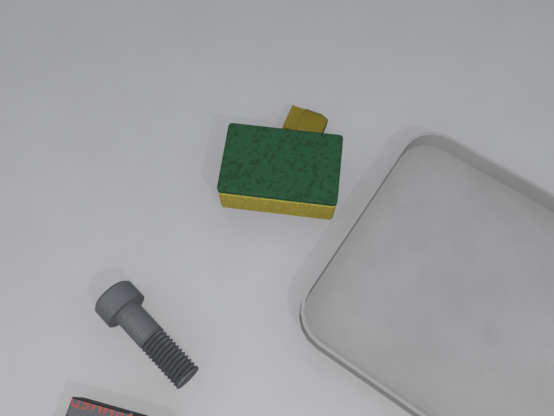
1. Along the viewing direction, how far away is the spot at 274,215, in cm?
About 40.2 cm.
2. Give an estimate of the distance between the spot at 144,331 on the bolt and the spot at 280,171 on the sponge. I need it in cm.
About 14.8 cm.
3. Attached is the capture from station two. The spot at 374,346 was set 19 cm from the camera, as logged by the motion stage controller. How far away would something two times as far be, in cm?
38 cm.
